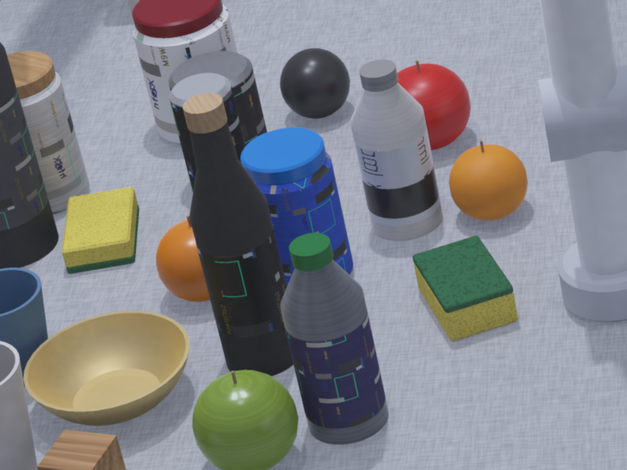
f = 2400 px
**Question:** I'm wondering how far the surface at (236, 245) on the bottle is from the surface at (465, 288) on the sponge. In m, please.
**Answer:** 0.19 m

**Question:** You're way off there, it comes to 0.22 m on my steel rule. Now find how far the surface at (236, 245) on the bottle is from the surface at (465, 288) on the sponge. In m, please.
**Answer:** 0.22 m

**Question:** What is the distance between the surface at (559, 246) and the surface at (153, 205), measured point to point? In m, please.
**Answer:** 0.45 m

